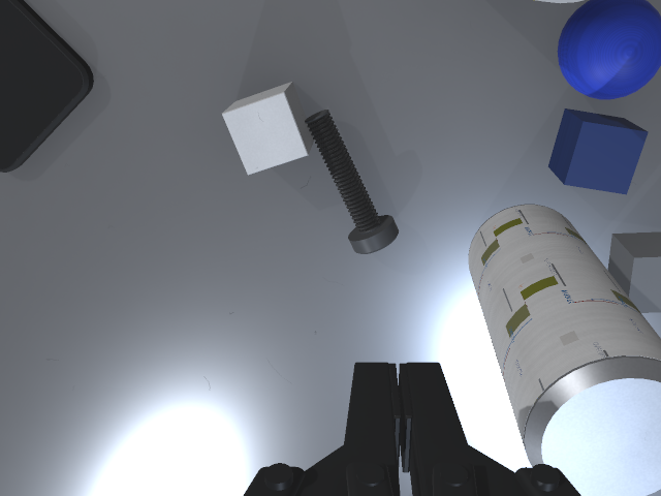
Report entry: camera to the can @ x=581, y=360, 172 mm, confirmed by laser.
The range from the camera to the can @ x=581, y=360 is 172 mm.
